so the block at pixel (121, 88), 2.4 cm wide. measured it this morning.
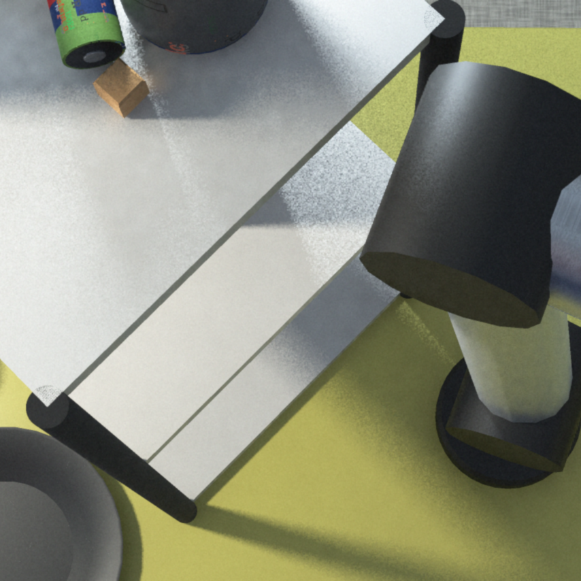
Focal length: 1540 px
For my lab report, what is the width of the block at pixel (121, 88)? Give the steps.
Physical size ≈ 2.4 cm (as stated)
No estimate is needed, so the answer is 2.4 cm.
